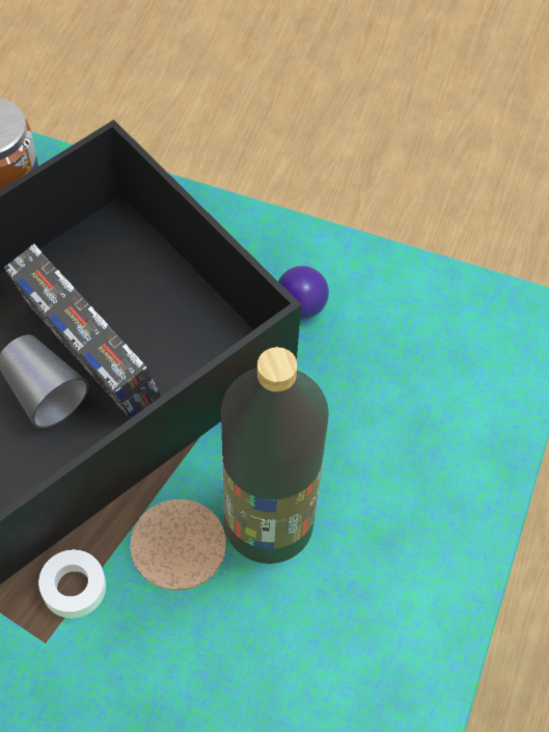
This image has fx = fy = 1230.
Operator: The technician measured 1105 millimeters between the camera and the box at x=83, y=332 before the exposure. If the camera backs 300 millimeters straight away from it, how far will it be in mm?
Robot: 1405
